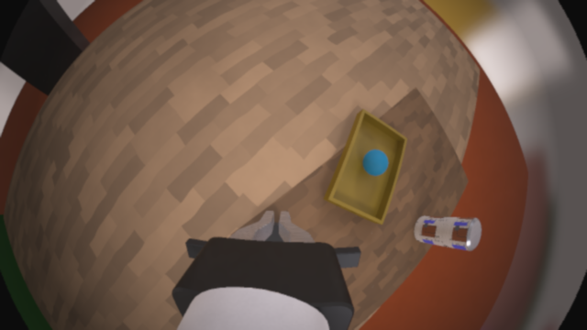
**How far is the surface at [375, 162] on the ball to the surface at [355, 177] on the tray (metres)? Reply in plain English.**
0.046 m or so.

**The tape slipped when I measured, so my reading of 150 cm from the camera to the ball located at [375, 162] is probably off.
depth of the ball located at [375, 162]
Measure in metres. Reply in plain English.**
It's roughly 0.277 m from the lens.

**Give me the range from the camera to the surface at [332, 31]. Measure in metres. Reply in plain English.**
Maybe 0.365 m.

